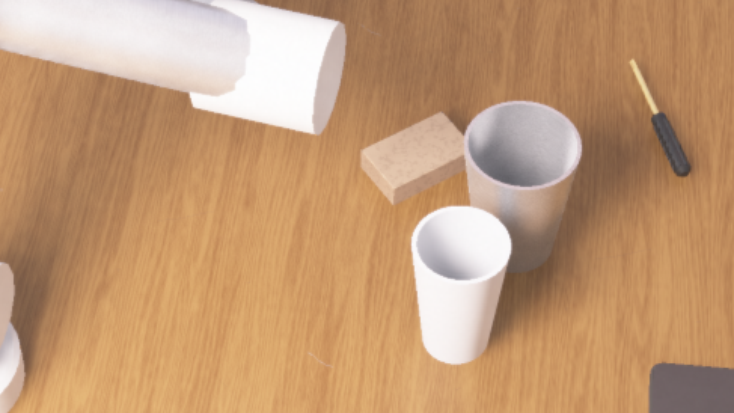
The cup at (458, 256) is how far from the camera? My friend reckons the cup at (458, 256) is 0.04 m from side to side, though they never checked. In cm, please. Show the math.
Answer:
Actual span ≈ 5.9 cm
Edge pixels: (416, 284), (501, 284)
Apparent span = 501 - 416 = 85 px
Focal length ≈ 2090 px
Distance from the camera = focal length × actual span / apparent span = 2090 × 5.9 / 85 = 145.1 cm
